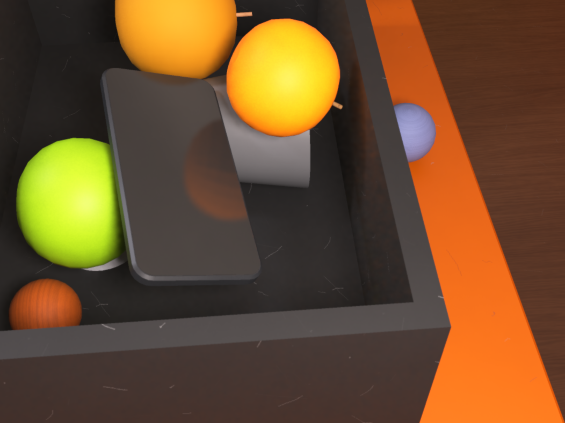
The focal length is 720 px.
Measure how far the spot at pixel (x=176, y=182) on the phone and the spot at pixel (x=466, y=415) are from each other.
Roughly 20.6 centimeters.
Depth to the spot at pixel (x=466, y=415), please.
Roughly 39.8 centimeters.
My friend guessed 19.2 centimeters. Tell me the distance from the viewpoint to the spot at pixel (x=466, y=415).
Roughly 39.8 centimeters.
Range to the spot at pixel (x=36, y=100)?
Roughly 56.5 centimeters.
